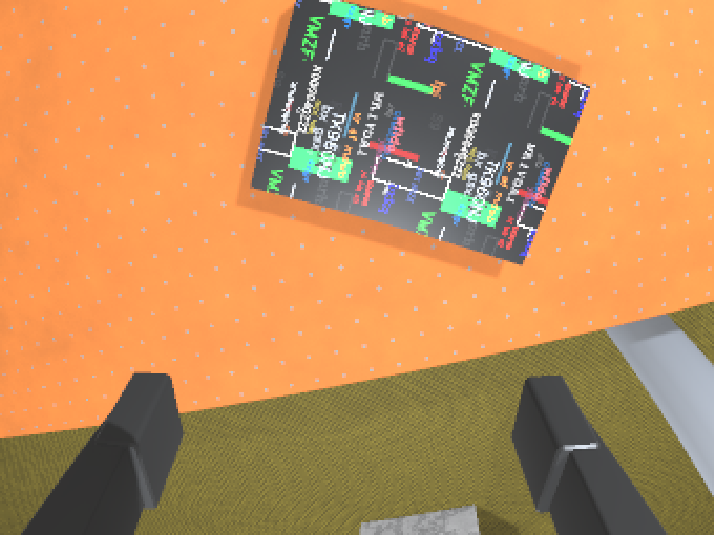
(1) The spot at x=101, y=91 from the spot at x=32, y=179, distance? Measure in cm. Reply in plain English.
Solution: I get 9.2 cm.
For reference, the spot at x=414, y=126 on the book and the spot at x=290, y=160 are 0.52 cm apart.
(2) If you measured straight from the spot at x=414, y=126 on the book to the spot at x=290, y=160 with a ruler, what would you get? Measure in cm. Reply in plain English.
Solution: Roughly 7.6 cm. The 0.52 cm figure must have the wrong number or unit.
